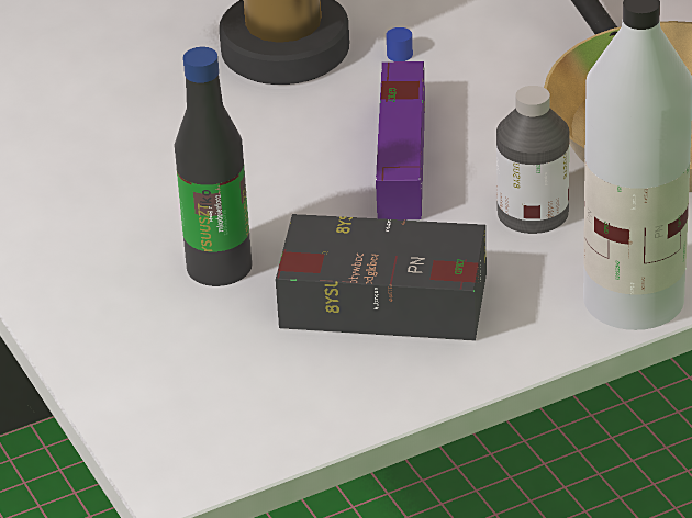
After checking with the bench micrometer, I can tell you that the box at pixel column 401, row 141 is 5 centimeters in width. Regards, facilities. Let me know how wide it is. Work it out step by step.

Actual size ≈ 5.0 cm (your figure)
No estimate is needed, so the answer is 5.0 cm.
